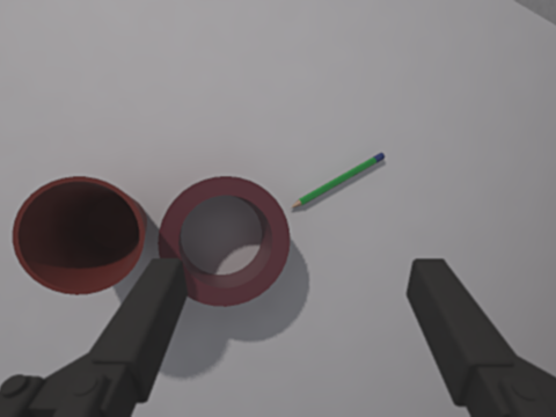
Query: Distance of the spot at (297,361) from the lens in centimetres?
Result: 35
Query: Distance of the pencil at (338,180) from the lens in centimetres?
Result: 34.5
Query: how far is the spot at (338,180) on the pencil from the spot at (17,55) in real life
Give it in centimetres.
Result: 29.6
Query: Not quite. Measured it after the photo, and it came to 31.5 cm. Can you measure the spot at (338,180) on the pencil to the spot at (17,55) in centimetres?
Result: 31.5
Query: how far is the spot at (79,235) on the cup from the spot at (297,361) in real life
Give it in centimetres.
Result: 25
